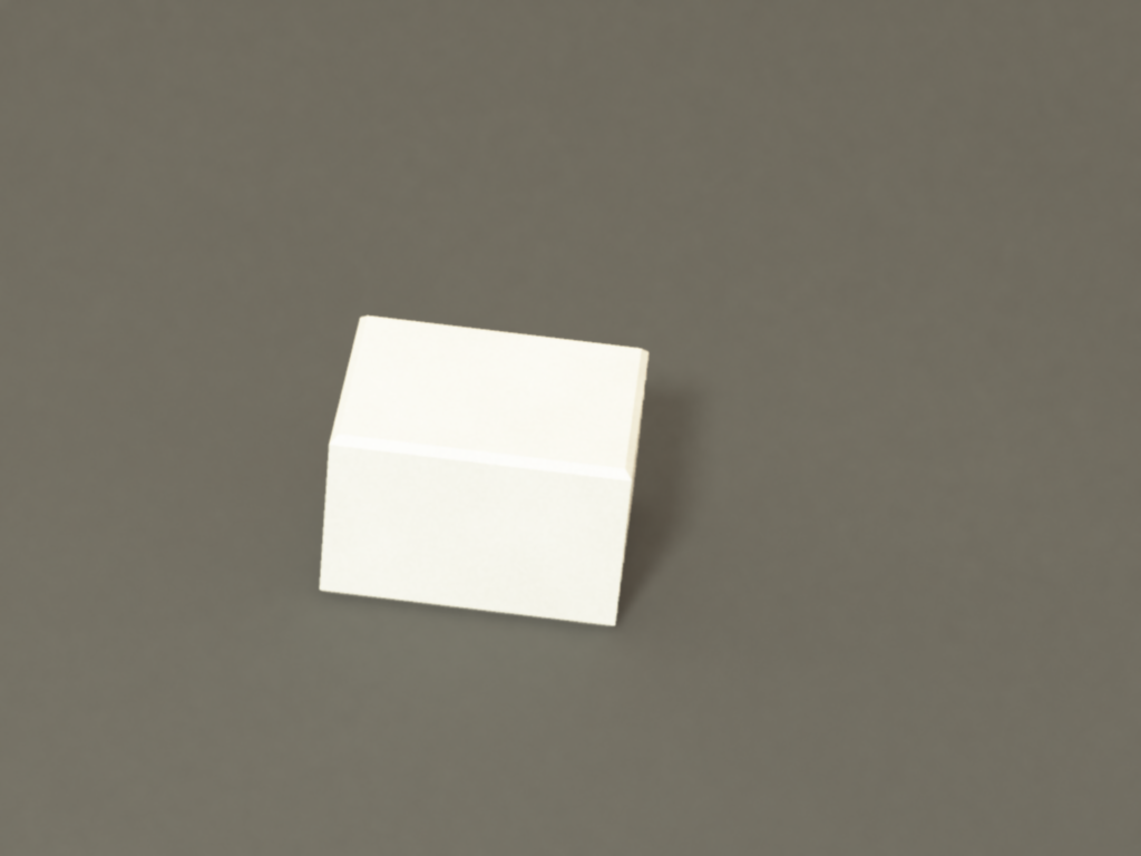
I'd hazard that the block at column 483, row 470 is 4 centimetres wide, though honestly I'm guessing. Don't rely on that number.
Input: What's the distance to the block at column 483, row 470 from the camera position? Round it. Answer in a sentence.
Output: The block at column 483, row 470 has a depth from the camera of 64 centimetres.
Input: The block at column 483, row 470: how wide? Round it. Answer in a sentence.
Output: The width across the block at column 483, row 470 works out to 5 centimetres.
